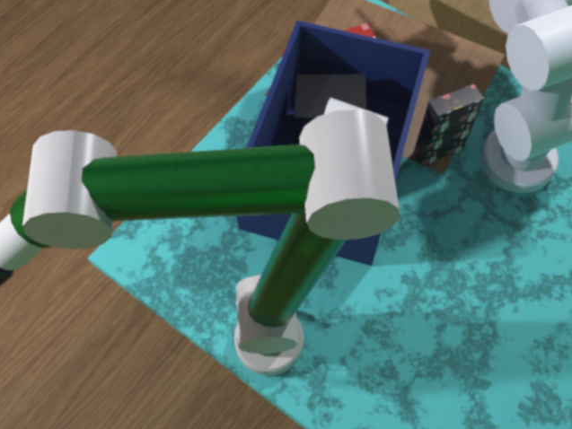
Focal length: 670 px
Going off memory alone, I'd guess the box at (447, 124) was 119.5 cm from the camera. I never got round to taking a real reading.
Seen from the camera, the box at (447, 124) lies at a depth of 121.4 cm.
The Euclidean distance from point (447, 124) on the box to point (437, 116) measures 4.8 cm.
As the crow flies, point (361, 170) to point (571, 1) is 81.6 cm.
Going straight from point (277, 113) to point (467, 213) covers 41.2 cm.
